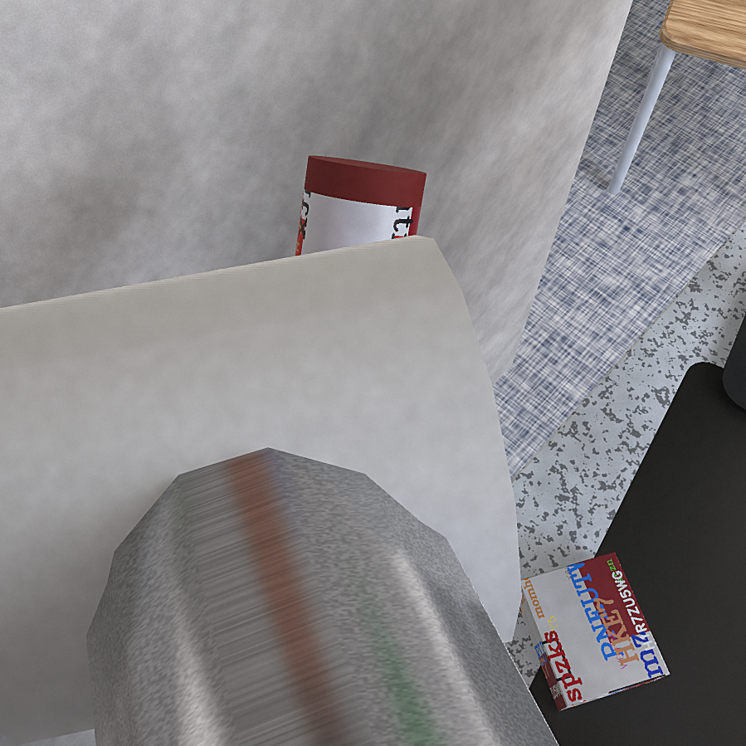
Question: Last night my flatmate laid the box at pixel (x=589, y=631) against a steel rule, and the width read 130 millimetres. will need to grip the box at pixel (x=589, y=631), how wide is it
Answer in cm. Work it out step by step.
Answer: Physical size = 13.0 cm (from the question)
So the width is 13.0 cm.
